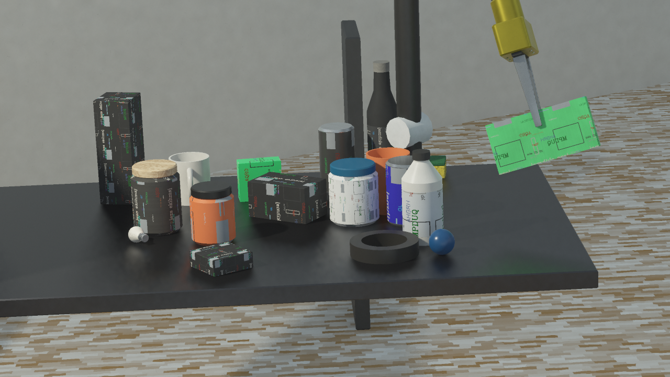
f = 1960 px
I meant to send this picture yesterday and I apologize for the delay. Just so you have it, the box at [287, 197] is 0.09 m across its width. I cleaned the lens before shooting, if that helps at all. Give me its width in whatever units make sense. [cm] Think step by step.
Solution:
Physical size ≈ 9.0 cm (as stated)
Answer: 9.0 cm
